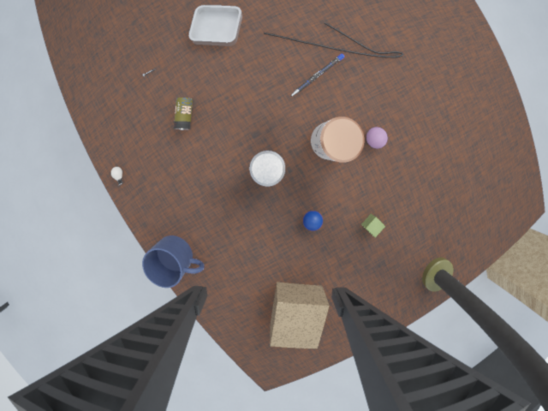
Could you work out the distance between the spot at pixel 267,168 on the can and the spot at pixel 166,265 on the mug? about 34.9 cm
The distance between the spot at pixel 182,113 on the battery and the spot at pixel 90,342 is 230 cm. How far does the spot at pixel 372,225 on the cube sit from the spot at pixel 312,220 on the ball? about 13.1 cm
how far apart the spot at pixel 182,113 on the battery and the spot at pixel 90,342 230 cm
